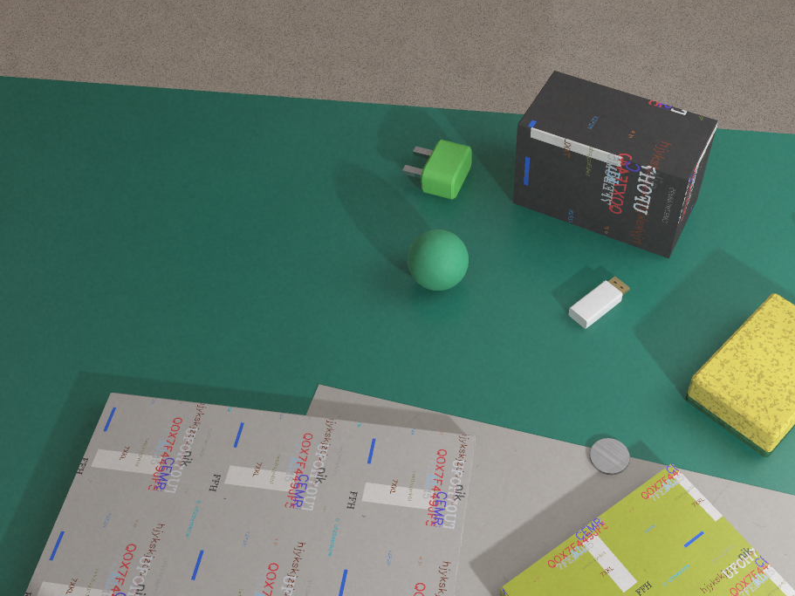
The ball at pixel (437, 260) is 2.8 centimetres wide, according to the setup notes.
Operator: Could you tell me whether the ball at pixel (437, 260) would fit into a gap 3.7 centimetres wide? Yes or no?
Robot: Yes.
